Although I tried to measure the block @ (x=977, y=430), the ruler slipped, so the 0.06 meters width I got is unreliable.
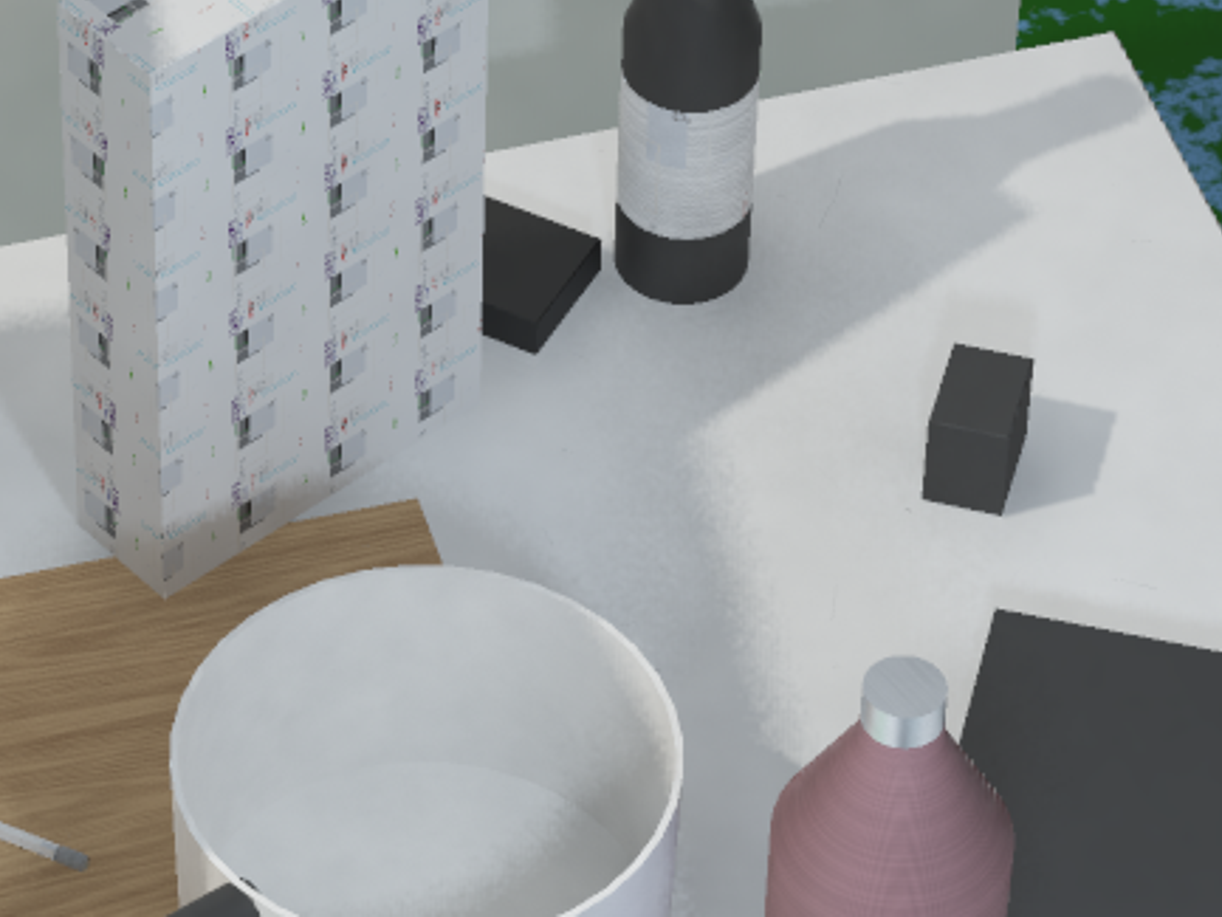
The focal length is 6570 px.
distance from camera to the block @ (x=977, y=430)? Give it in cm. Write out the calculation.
Physical size ≈ 4.0 cm
Edges: (929, 419), (1023, 439)
Size in pixels = √((1023 - 929)² + (439 - 419)²) = 96 px
Depth = focal length × physical size / size in pixels = 6570 × 4.0 / 96 = 273.8 cm
